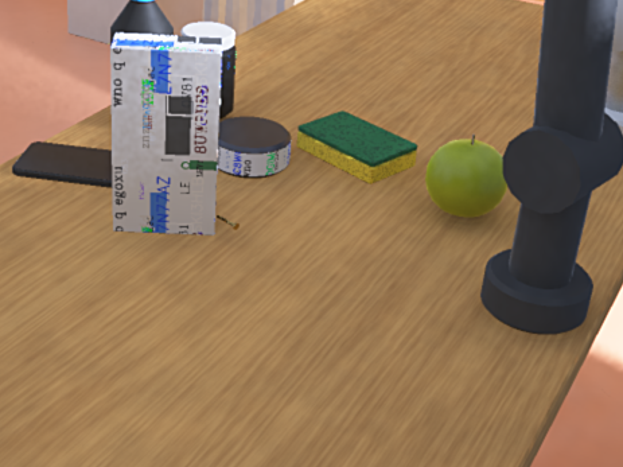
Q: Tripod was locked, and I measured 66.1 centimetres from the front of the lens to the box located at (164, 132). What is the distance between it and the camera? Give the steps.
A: Distance from the camera ≈ 66.1 cm (from the question)
So the depth is 66.1 cm.
